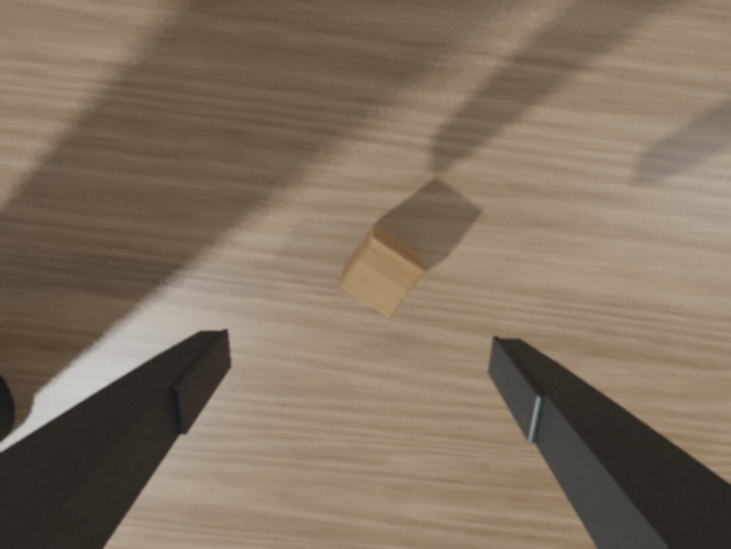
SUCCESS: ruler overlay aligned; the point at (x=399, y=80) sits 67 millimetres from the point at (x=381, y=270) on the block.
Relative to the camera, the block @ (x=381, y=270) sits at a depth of 124 millimetres.
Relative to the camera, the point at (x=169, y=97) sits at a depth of 130 millimetres.
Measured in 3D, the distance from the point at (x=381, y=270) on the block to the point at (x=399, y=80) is 67 millimetres.
